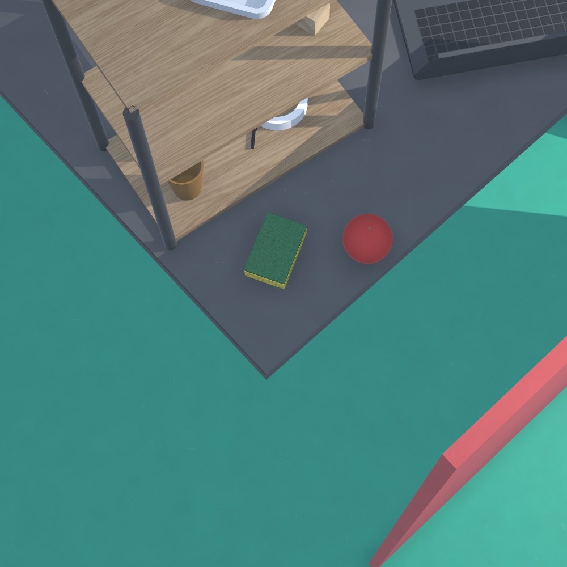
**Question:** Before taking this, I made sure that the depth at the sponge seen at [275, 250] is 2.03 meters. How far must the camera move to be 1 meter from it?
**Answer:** That would be 1.03 meters.

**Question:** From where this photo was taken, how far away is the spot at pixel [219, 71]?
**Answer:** The spot at pixel [219, 71] sits 1.89 meters from the camera.

